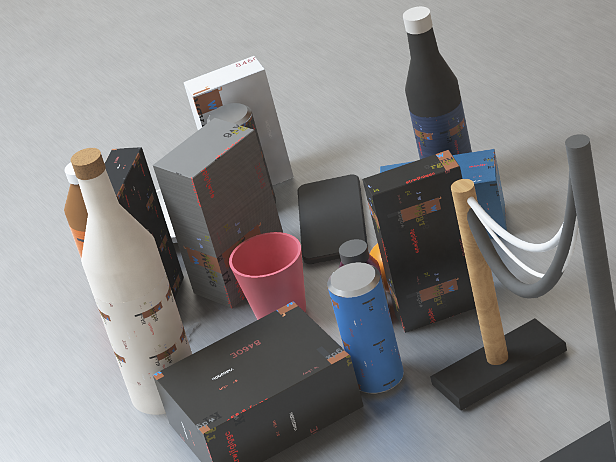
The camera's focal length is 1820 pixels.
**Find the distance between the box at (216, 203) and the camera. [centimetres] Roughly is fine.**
194 centimetres

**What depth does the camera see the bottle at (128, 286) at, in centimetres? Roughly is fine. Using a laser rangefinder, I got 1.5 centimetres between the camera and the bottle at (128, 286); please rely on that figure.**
1.5 centimetres can't be right. It looks like about 179 centimetres.

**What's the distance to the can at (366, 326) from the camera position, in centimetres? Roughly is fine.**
178 centimetres

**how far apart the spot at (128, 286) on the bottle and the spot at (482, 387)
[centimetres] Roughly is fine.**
36 centimetres

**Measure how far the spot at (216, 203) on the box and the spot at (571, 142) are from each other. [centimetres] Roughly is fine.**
58 centimetres

